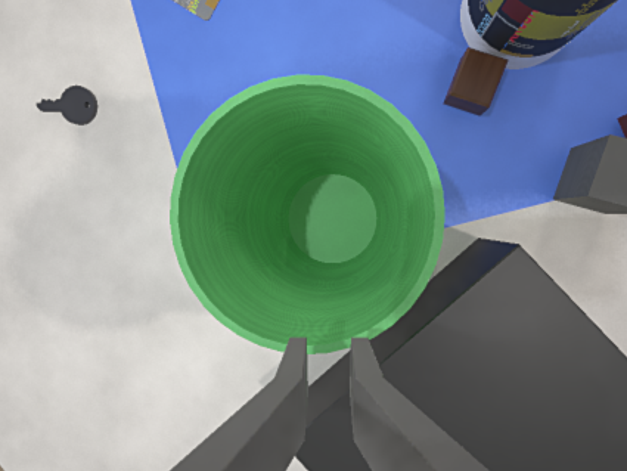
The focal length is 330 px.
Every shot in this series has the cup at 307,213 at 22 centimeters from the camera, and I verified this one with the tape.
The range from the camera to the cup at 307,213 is 22 centimeters.
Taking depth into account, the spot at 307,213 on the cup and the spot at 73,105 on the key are 18 centimeters apart.
